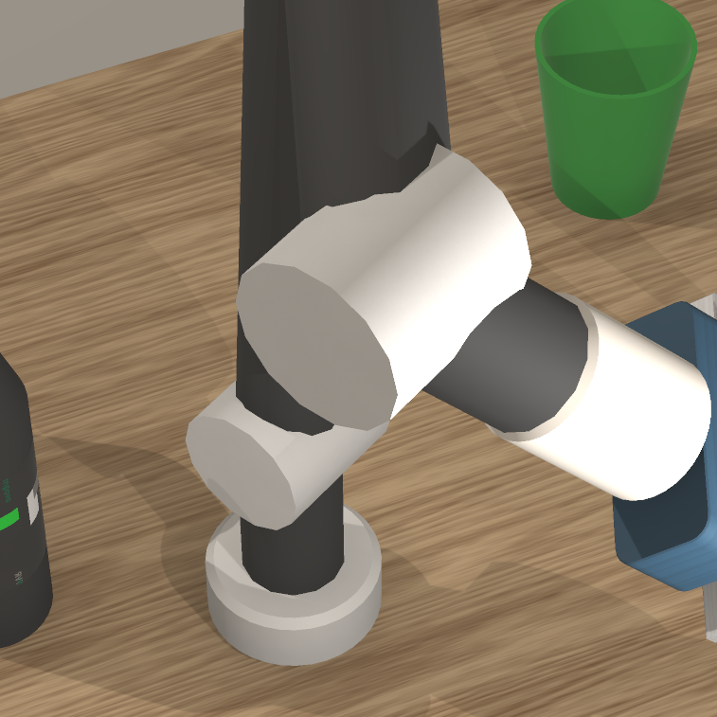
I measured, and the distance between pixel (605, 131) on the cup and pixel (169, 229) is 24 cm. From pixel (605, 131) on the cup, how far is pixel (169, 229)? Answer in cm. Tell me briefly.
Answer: 24 centimetres
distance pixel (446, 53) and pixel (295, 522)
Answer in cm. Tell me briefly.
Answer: I get 42.8 centimetres.
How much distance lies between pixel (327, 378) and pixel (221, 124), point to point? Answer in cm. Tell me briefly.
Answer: 76.3 centimetres
